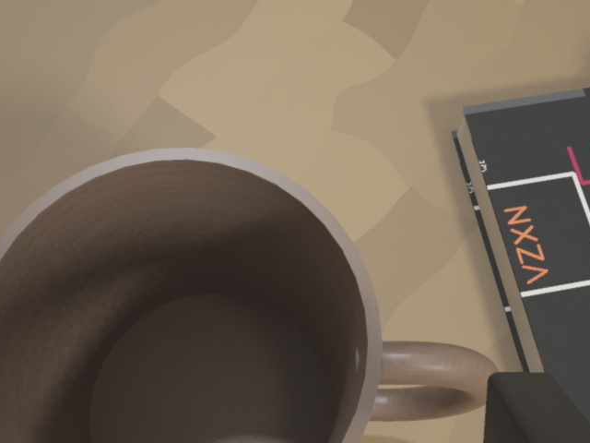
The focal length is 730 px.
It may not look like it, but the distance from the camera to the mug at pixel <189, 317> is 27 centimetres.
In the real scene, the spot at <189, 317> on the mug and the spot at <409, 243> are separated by 9 centimetres, point to point.
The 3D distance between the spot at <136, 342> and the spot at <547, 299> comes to 15 centimetres.
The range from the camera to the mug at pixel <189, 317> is 27 centimetres.
